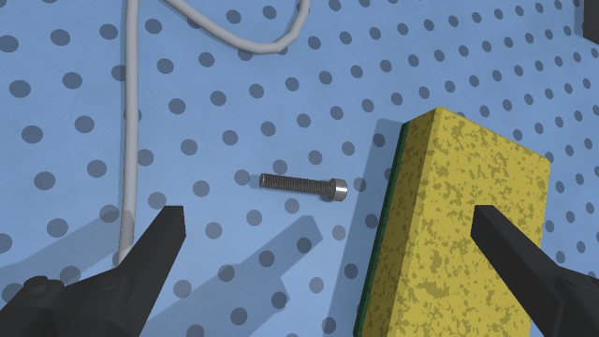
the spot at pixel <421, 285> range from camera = 16.5 cm.
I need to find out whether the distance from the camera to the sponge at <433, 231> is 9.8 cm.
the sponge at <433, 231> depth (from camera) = 17.2 cm.
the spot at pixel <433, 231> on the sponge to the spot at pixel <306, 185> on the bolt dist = 5.3 cm.
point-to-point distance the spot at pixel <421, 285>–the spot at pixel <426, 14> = 13.8 cm.
